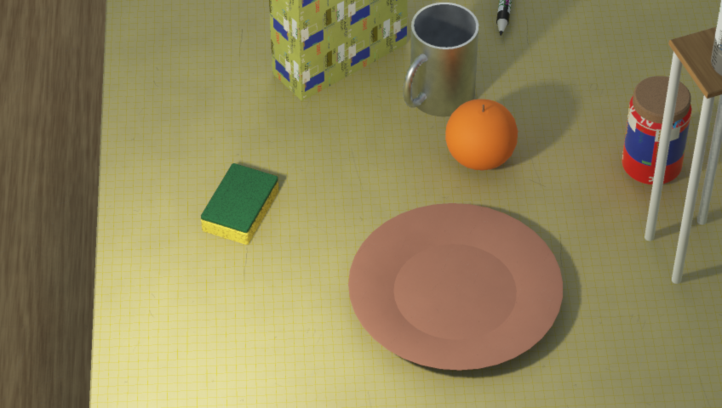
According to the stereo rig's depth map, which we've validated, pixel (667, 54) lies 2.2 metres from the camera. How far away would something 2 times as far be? 4.4 metres
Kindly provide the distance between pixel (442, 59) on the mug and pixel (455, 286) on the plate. 0.24 metres
